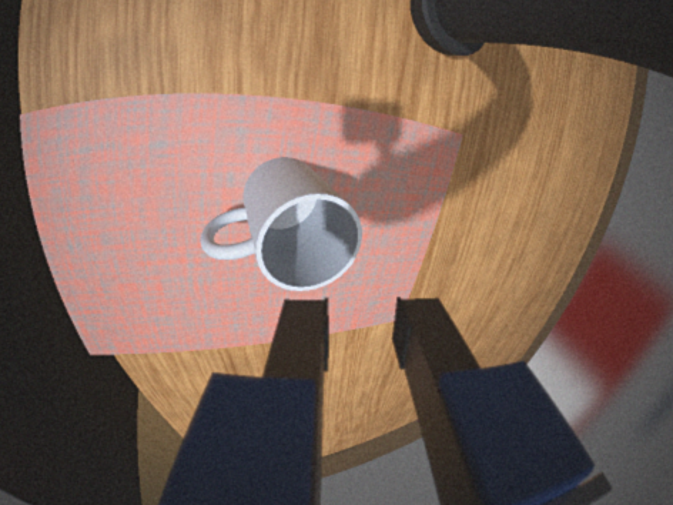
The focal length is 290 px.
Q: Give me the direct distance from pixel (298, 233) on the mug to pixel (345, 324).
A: 173 mm
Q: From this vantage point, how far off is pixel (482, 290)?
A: 481 mm
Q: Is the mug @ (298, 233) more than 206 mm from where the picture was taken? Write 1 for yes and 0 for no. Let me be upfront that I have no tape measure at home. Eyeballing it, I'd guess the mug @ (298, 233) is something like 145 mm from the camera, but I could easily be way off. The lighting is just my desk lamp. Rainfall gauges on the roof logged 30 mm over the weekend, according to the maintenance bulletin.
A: 1
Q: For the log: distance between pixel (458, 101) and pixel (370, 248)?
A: 191 mm
